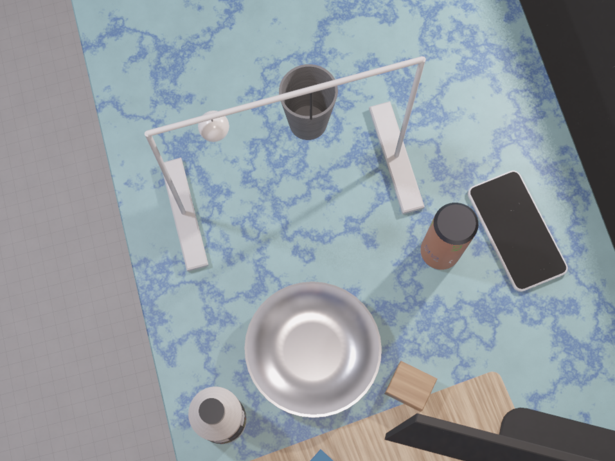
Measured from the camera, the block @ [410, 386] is 1.115 metres away.
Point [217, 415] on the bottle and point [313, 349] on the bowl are 0.196 metres apart.
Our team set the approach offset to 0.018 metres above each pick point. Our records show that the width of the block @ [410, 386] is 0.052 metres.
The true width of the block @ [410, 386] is 0.052 metres.
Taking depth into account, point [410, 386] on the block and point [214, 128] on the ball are 0.426 metres apart.
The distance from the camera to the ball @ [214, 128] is 0.958 metres.
